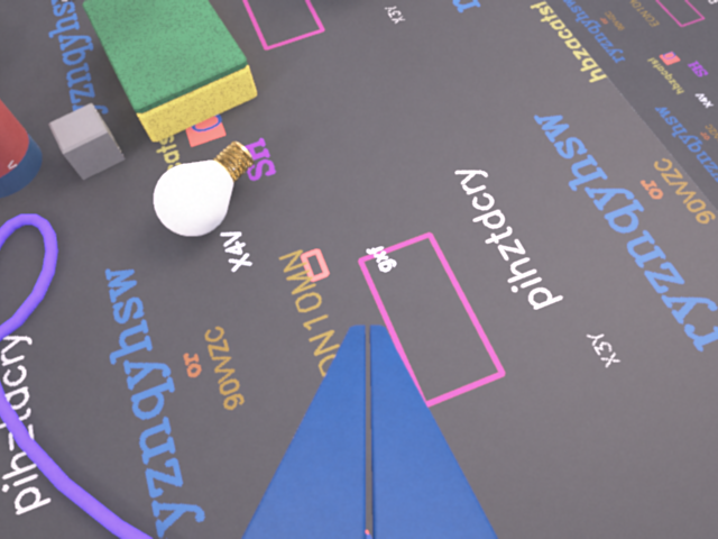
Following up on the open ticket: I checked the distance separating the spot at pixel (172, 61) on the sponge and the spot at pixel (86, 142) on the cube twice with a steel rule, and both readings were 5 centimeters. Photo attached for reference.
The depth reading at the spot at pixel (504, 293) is 22 centimeters.
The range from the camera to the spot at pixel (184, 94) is 26 centimeters.
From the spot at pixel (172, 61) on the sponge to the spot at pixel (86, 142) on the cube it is 5 centimeters.
